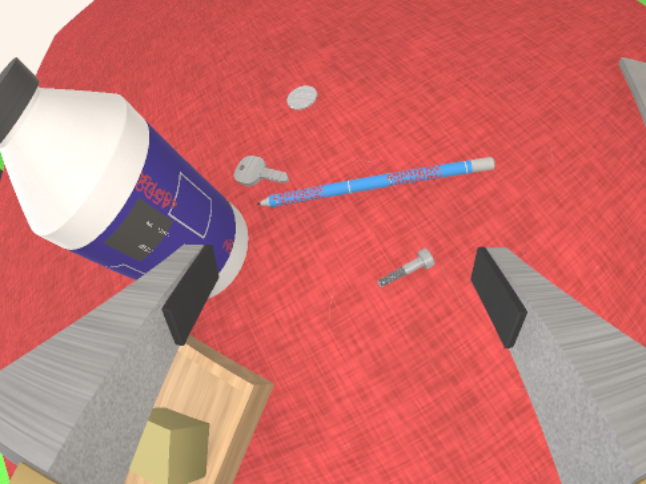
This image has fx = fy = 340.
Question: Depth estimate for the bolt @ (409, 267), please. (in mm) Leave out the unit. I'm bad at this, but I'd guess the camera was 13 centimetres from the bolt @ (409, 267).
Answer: 153

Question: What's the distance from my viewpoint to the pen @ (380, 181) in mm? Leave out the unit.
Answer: 173

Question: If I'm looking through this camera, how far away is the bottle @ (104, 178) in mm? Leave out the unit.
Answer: 94

